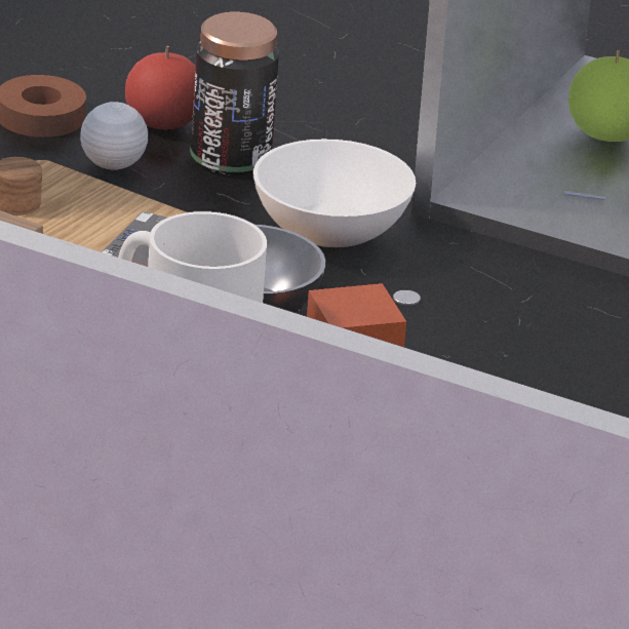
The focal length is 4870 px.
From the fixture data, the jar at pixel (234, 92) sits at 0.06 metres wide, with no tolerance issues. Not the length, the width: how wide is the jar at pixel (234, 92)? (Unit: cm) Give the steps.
Actual size = 6.0 cm (given)
There's nothing to calculate: the width is 6.0 cm.
